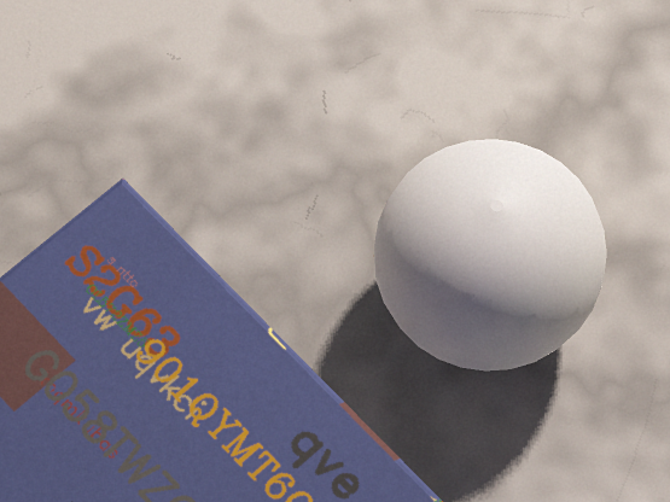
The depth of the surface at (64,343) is 0.253 m.
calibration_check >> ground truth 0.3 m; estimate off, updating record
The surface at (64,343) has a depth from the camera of 0.3 m.
